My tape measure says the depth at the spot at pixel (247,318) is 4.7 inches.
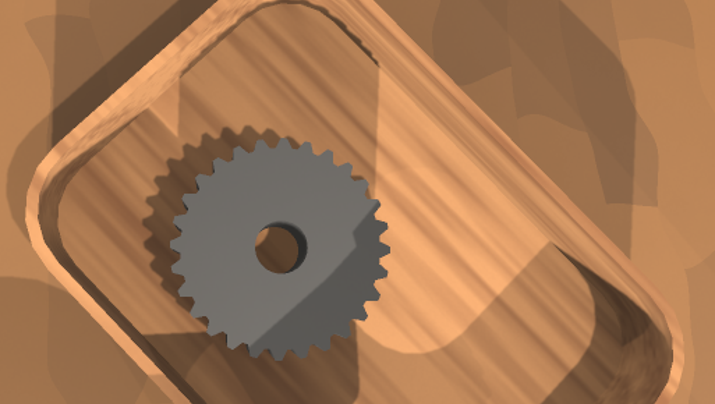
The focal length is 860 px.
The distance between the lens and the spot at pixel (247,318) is 4.7 inches.
